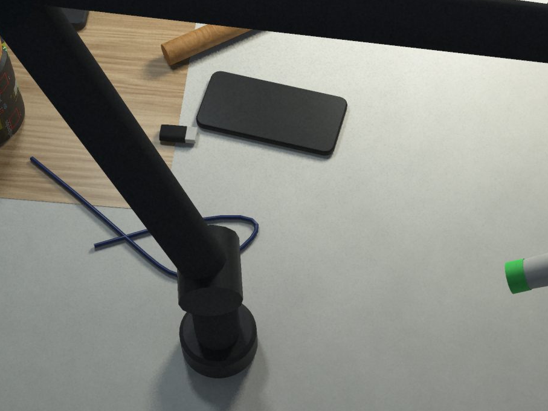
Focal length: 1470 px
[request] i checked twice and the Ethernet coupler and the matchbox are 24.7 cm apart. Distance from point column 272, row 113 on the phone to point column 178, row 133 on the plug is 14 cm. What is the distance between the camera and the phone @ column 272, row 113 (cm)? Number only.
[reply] 214.3
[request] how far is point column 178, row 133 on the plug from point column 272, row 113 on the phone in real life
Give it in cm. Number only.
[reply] 14
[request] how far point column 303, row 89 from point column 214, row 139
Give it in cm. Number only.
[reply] 15.2
